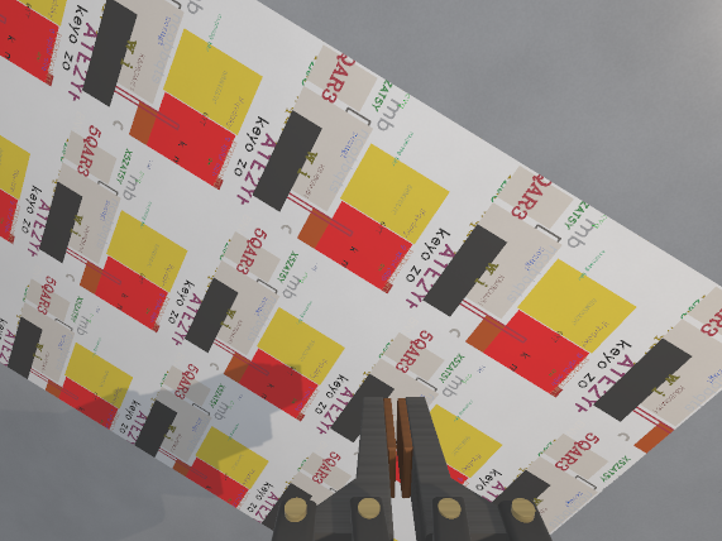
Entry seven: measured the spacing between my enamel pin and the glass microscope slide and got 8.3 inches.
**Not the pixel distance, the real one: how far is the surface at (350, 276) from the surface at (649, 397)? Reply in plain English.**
I get 4.6 inches.

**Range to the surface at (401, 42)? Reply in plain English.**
Around 5.5 inches.

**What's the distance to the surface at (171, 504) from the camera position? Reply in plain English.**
About 9.4 inches from the camera.

